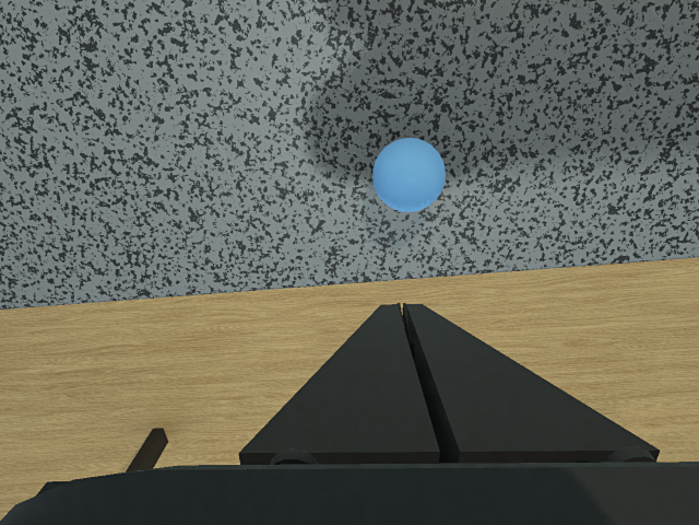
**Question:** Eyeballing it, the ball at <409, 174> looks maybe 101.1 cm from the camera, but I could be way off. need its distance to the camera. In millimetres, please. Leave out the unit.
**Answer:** 225

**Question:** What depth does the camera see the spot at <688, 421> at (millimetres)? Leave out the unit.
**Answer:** 1361

